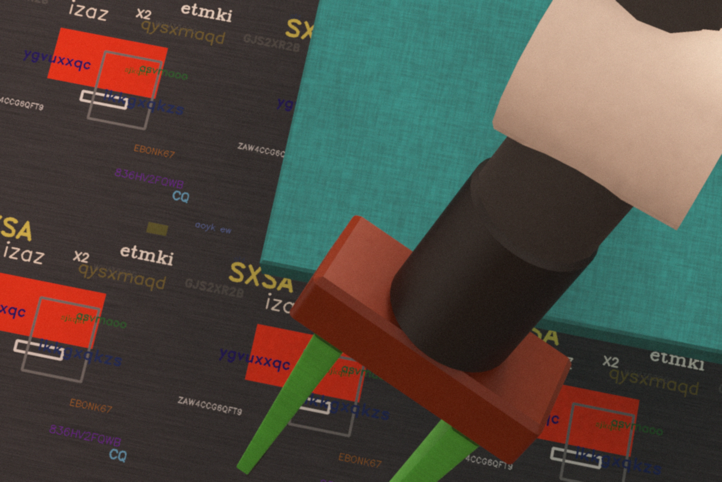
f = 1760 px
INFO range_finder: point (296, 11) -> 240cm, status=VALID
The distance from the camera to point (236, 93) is 236.6cm.
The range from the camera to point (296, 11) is 240cm.
